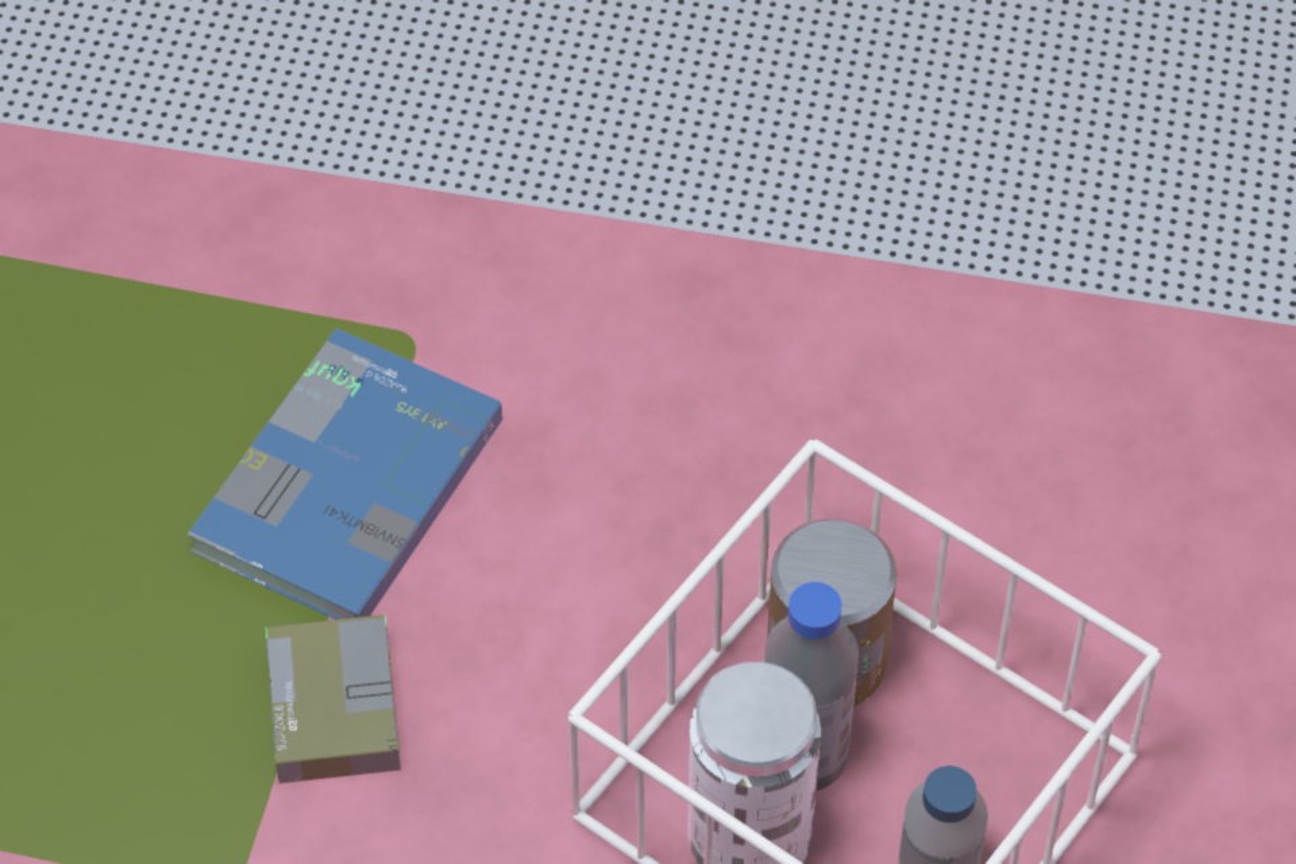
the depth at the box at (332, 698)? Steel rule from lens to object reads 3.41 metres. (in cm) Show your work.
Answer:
Depth = 341.0 cm (from the question)
Answer: 341.0 cm
